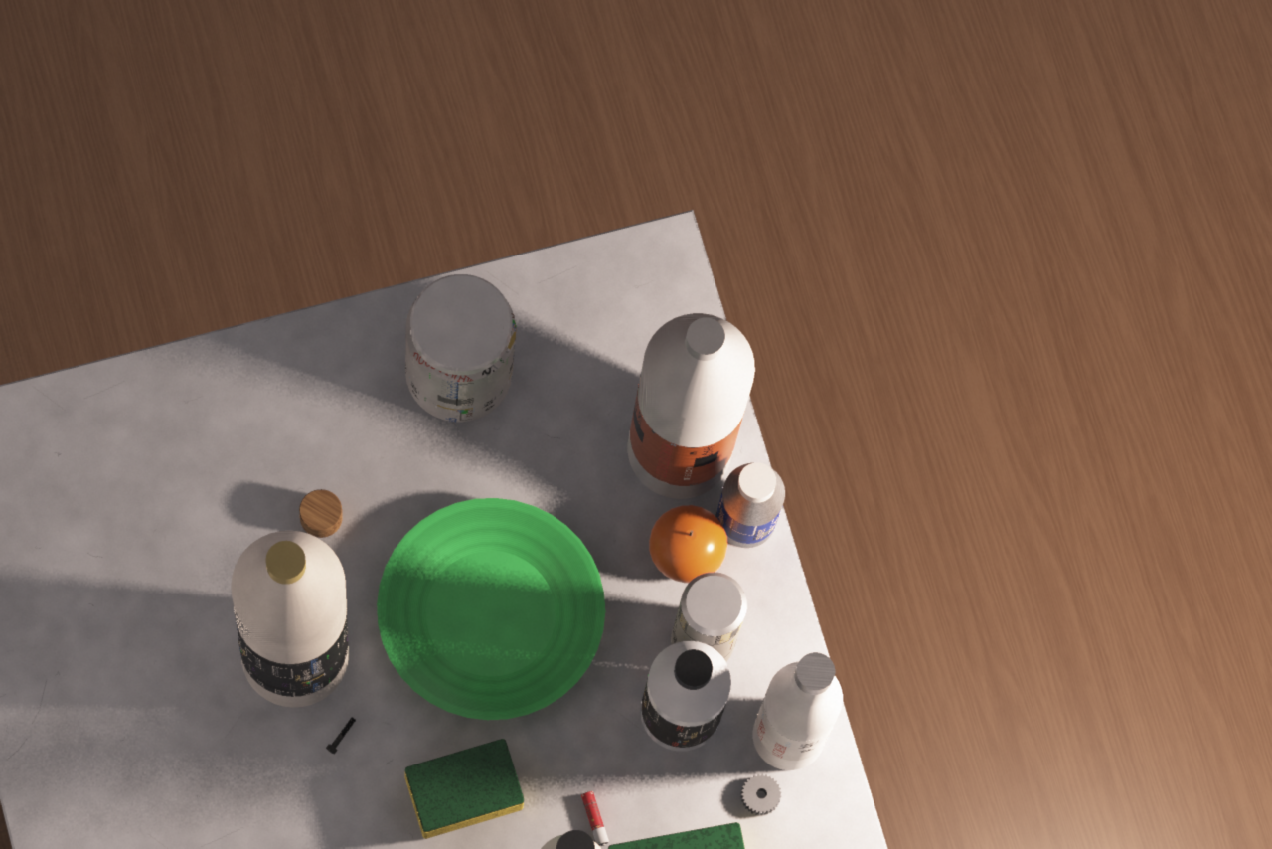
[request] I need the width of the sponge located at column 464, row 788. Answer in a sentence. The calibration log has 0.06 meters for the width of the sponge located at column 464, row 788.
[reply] The width across the sponge located at column 464, row 788 works out to 0.06 meters.
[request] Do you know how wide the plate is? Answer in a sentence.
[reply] The plate has a width of 0.19 meters.
